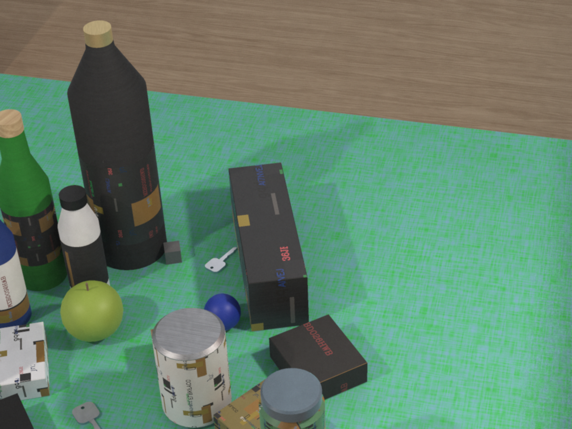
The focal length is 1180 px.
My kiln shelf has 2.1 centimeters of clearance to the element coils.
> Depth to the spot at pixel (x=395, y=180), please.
approximately 154.2 centimeters
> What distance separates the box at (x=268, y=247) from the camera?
approximately 133.5 centimeters
